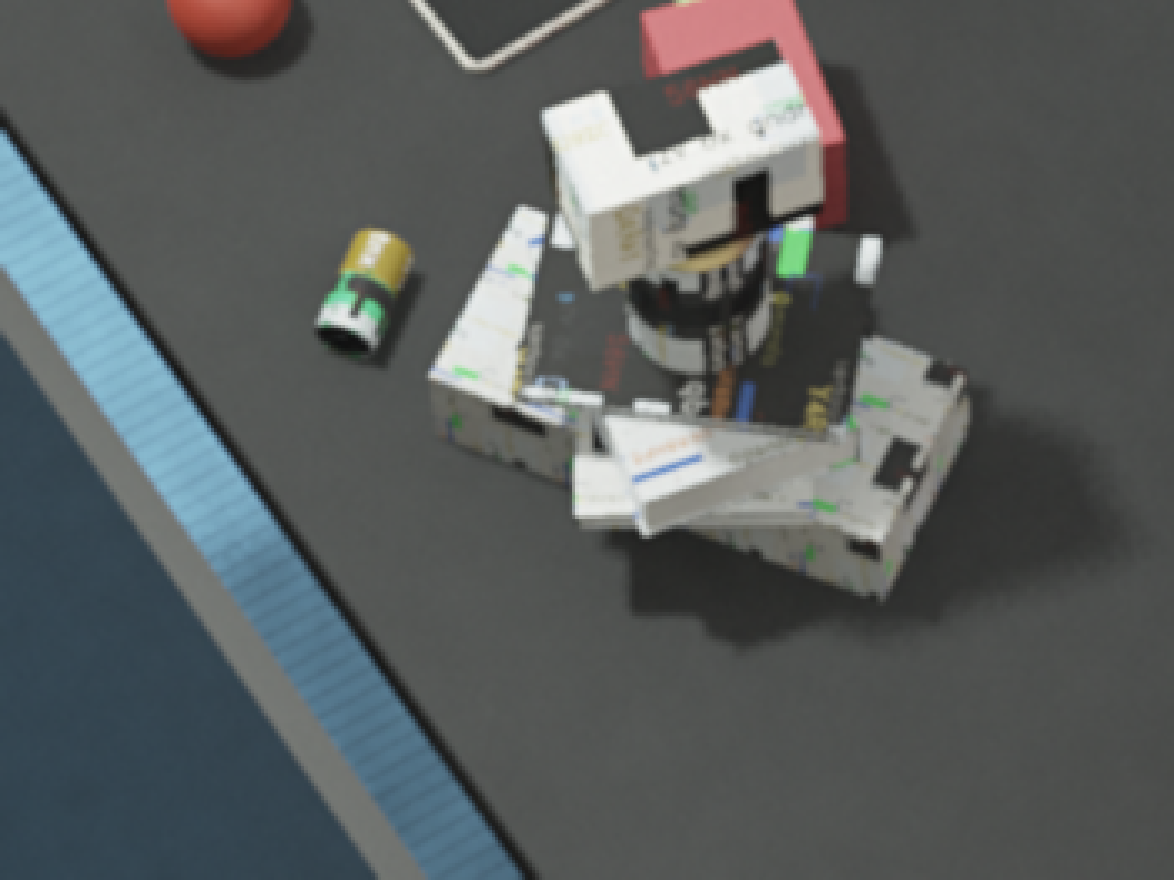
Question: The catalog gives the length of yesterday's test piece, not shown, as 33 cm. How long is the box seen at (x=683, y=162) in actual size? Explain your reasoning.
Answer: Depth: about 441.8 cm
Endpoints: (555, 206), (809, 121)
Span in pixels = sqrt((809 - 555)^2 + (206 - 121)^2) = 268 px
Focal length: about 8790 px
Physical span = depth * span in pixels / focal length = 441.8 * 268 / 8790 = 13.5 cm
